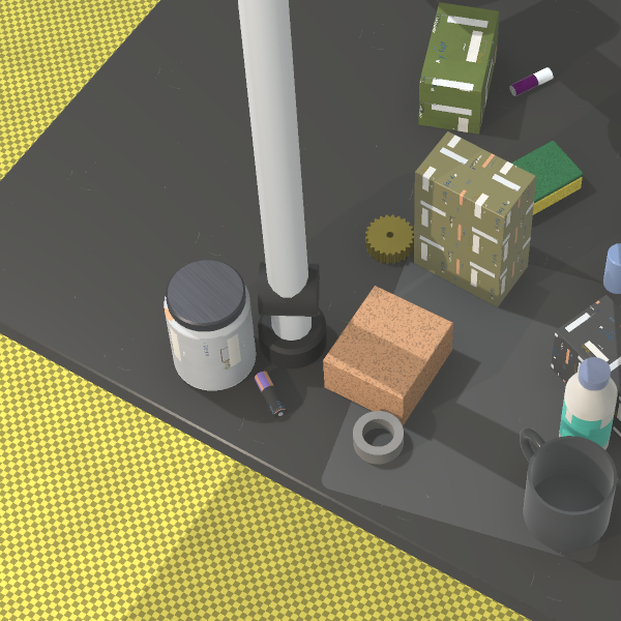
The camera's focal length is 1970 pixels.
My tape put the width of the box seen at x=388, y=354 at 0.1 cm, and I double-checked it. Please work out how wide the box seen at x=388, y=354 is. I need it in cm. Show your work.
0.1 cm can't be right, so I'll go by the picture.
Depth ≈ 199.2 cm
Opposite edges: (343, 332), (434, 377)
Size in pixels = √((434 - 343)² + (377 - 332)²) = 102 px
Real size = depth · size in pixels / focal length = 199.2 · 102 / 1970 = 10.3 cm
